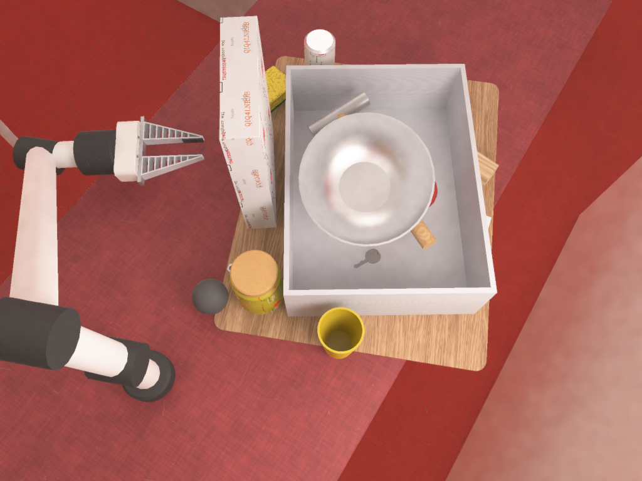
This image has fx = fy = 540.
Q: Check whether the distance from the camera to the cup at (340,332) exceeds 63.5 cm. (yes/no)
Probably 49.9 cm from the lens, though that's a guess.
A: yes
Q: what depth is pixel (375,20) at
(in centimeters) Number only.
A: 110.5
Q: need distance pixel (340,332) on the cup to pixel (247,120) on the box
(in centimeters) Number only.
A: 36.7
